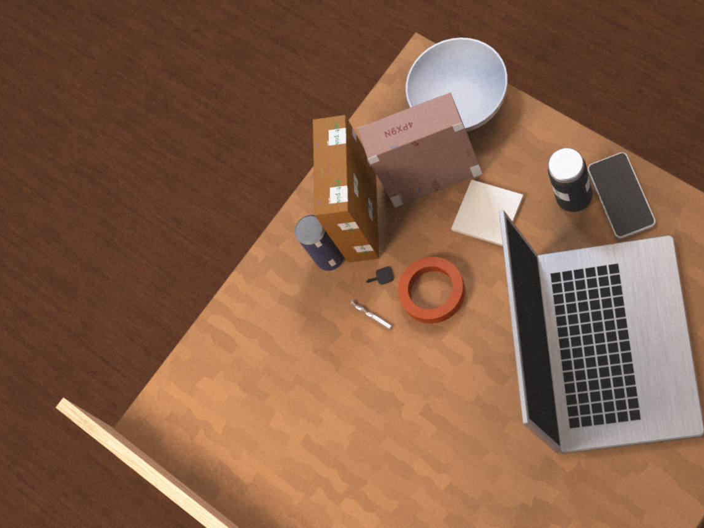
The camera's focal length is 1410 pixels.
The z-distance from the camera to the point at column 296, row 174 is 3.41 metres.
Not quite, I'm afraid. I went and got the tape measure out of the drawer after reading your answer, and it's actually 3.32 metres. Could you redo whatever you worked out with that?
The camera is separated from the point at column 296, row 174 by 3.32 metres.
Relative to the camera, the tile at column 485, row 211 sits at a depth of 2.33 metres.
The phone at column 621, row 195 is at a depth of 2.29 metres.
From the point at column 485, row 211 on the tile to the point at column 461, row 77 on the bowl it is 0.26 metres.
